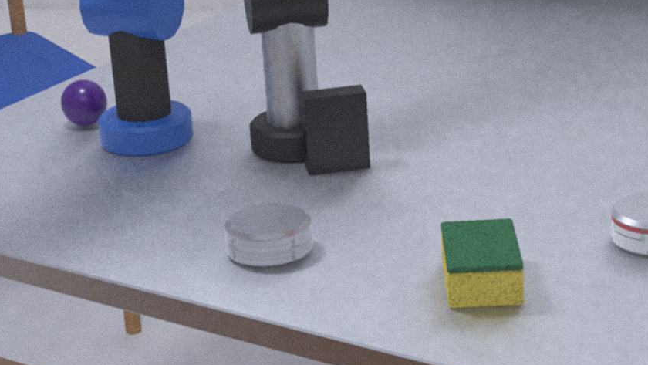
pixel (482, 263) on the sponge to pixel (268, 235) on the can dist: 0.2 metres
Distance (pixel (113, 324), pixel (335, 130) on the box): 1.2 metres
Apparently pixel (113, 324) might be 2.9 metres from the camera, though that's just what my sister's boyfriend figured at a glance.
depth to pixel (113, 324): 2.8 metres
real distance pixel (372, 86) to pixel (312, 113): 0.3 metres
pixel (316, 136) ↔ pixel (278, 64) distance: 0.1 metres
